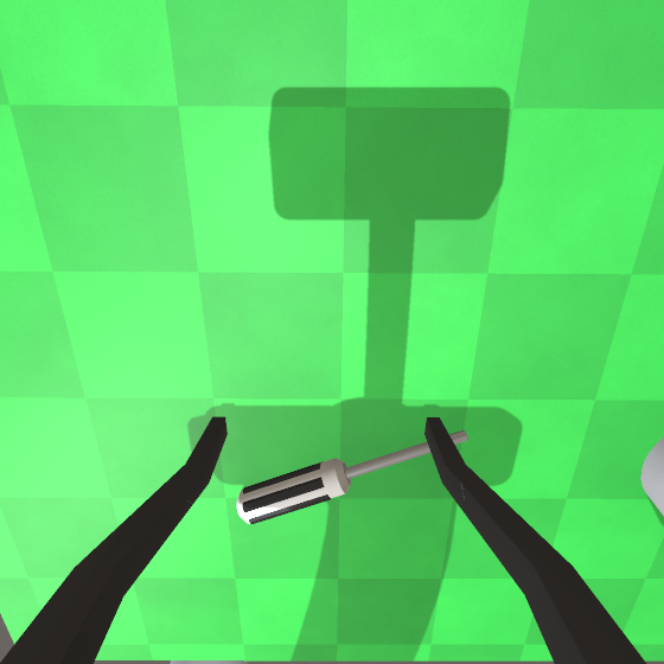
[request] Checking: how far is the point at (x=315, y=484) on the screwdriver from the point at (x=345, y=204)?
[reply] ~12 centimetres.
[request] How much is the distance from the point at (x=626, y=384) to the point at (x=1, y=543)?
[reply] ~32.4 centimetres.
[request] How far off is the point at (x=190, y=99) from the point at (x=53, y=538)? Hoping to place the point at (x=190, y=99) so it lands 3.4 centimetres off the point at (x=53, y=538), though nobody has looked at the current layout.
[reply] ~22.7 centimetres.
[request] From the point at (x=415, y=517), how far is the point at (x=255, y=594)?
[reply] ~10.5 centimetres.
